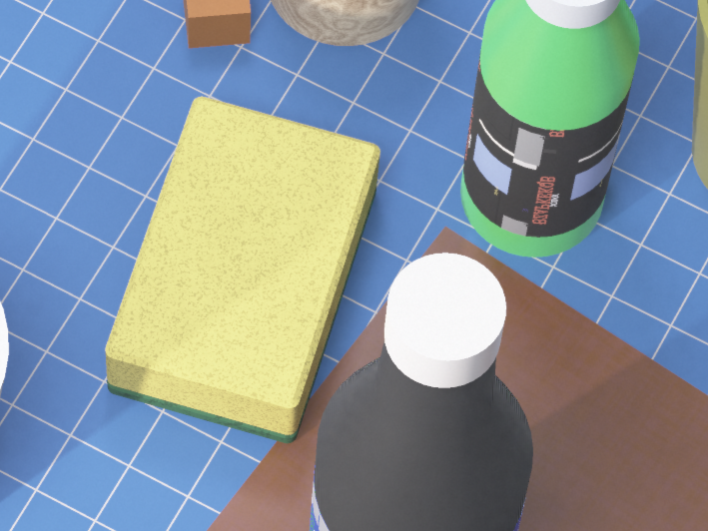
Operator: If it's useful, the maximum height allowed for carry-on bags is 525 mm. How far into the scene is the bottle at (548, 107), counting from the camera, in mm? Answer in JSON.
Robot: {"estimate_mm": 1066}
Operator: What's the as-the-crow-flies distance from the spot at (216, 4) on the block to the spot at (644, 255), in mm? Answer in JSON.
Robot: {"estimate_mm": 164}
